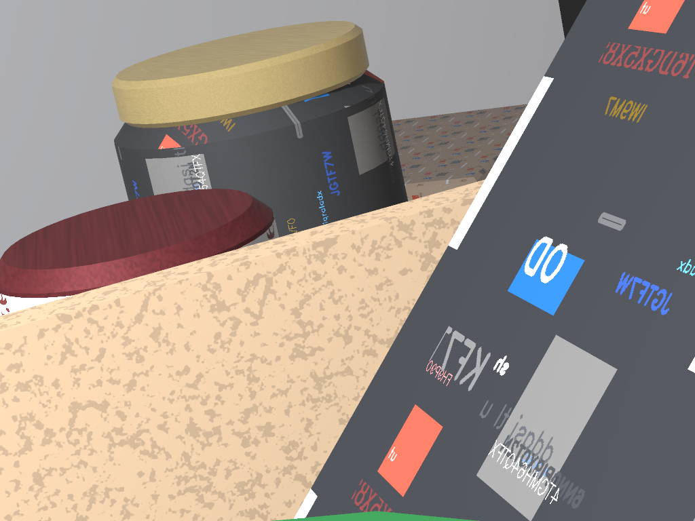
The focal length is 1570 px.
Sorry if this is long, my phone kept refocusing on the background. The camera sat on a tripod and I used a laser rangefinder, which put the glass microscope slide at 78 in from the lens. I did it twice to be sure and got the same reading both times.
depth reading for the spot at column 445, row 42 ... 128.4 in
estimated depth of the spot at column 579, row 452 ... 8.6 in
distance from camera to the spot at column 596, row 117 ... 10.3 in
